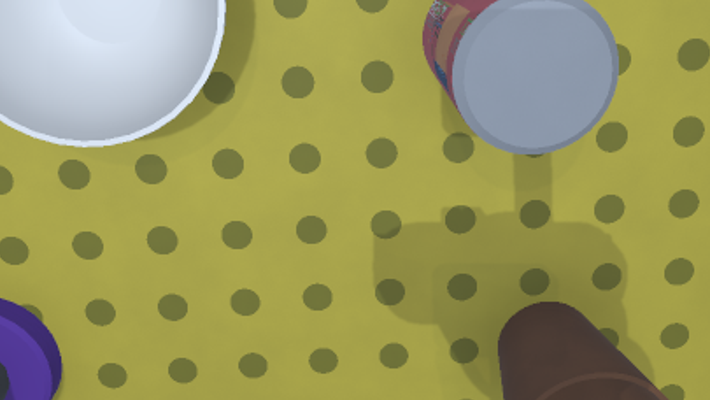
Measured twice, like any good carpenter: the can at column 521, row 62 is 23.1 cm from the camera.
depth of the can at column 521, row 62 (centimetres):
23.1
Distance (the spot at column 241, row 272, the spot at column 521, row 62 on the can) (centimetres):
18.5
